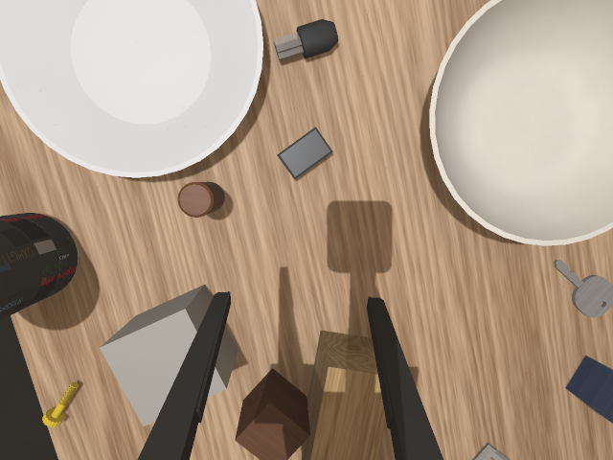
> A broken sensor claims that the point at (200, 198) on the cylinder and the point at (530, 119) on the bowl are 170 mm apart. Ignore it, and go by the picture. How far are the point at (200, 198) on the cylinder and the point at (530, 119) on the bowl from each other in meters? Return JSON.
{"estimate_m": 0.207}
